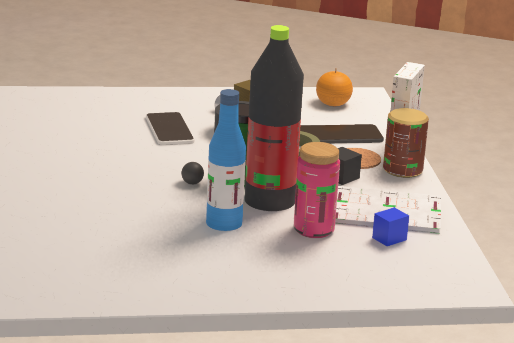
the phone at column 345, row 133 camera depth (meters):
2.61
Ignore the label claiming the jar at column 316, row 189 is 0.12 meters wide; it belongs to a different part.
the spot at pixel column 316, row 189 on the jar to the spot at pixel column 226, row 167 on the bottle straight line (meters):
0.15
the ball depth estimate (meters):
2.35
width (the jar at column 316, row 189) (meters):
0.07
